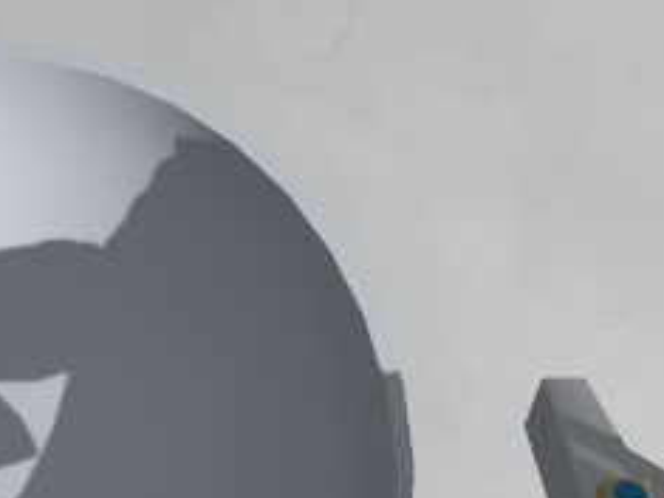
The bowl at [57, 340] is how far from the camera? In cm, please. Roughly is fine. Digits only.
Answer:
17
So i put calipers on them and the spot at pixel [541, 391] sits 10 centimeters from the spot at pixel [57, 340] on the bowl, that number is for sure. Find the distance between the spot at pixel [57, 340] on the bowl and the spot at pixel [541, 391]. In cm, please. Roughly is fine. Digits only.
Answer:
10
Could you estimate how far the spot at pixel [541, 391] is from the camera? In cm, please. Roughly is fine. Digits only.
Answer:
14
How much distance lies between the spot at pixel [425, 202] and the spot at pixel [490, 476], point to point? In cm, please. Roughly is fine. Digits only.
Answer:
6
